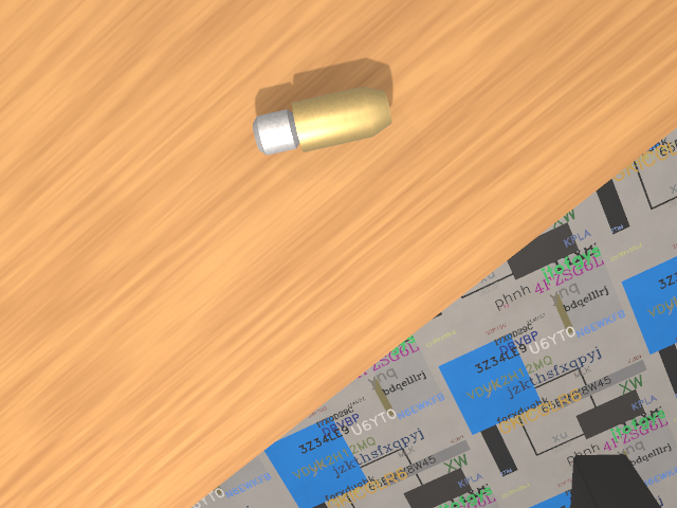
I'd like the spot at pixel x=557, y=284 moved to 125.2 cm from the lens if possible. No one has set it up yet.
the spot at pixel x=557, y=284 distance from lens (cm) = 110.7
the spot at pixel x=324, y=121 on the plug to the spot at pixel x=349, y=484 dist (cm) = 106.6
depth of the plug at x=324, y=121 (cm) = 22.9
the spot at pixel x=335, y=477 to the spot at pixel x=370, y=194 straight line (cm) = 102.6
